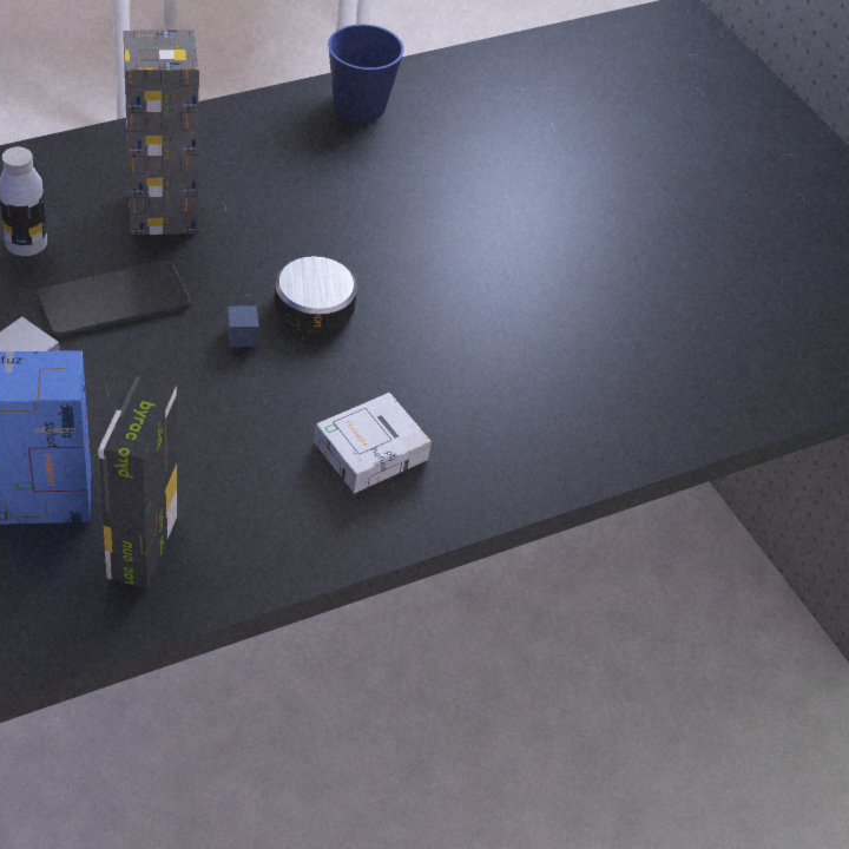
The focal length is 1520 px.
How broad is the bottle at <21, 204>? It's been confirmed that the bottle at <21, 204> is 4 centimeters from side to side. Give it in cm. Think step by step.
Real size = 4.0 cm (as stated)
So the width is 4.0 cm.
